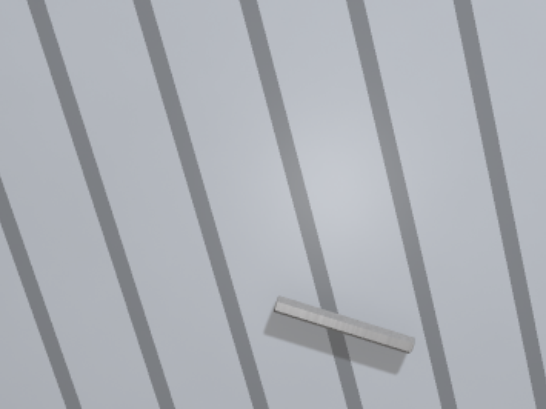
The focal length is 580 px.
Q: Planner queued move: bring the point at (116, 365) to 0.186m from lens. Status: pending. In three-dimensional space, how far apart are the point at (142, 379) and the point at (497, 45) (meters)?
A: 0.193m.
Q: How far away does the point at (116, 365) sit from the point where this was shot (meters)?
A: 0.243m.
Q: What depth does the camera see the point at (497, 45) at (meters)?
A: 0.218m.
